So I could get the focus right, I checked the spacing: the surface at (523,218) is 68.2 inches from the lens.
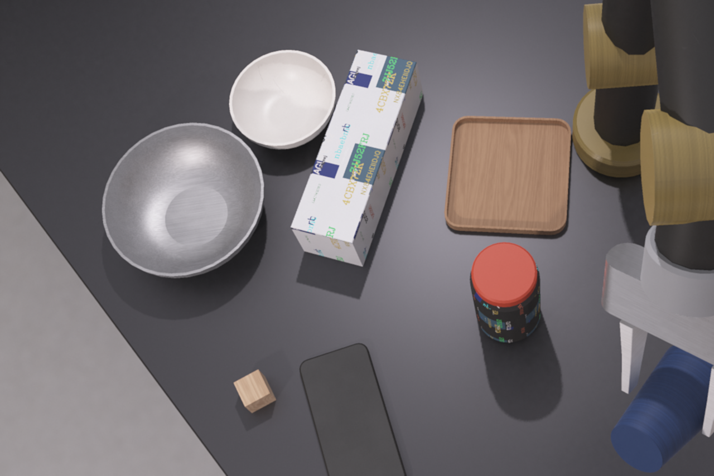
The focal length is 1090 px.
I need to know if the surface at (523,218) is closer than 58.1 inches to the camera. No.
